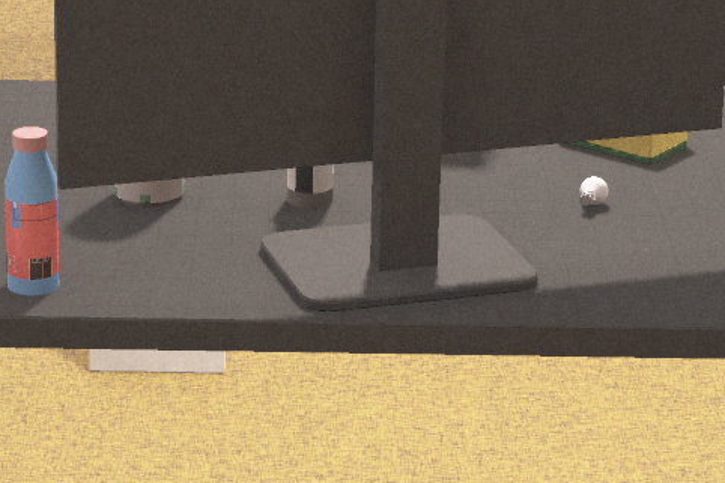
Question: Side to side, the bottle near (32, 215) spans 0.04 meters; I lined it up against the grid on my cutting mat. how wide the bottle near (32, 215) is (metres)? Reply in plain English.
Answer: From what you told me, 0.04 meters.

